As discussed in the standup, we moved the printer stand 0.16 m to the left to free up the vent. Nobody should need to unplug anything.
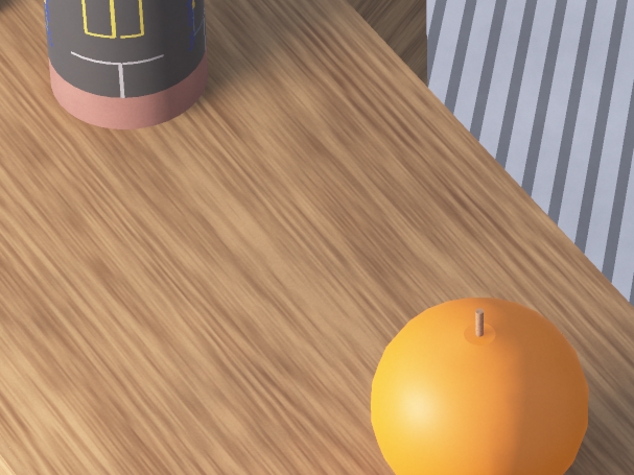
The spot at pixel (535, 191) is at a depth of 2.62 m.
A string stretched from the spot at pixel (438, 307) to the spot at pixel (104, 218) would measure 0.16 m.
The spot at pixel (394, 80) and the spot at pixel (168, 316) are 0.14 m apart.
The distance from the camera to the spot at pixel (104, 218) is 1.56 m.
